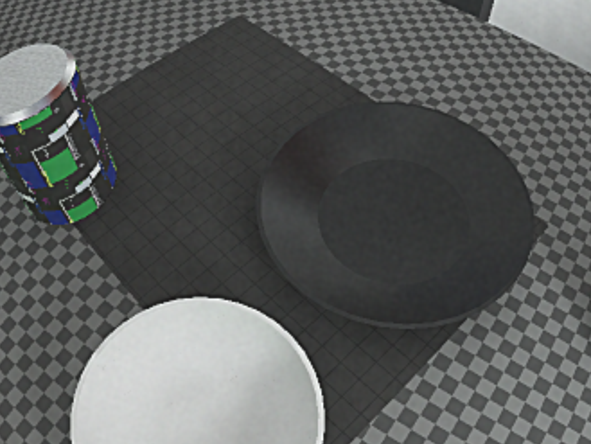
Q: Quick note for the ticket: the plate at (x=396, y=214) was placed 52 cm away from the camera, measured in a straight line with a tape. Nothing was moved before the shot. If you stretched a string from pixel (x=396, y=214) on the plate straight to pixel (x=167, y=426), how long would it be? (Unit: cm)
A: roughly 27.8 cm
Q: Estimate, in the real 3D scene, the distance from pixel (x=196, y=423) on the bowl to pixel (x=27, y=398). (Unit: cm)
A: roughly 15.8 cm
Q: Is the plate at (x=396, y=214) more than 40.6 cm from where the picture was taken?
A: yes
